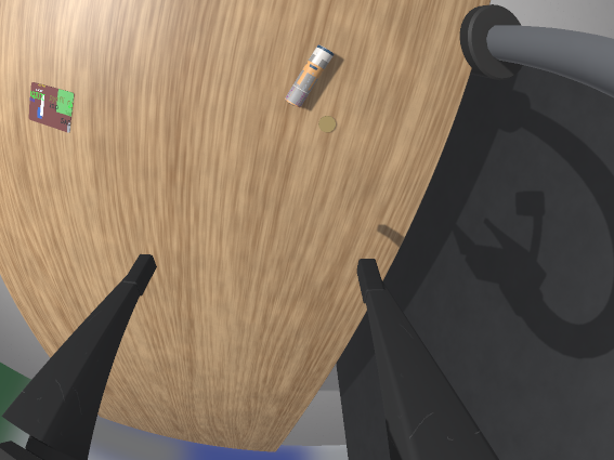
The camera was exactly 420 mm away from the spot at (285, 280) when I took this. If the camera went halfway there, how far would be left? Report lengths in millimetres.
210
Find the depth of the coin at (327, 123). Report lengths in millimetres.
296
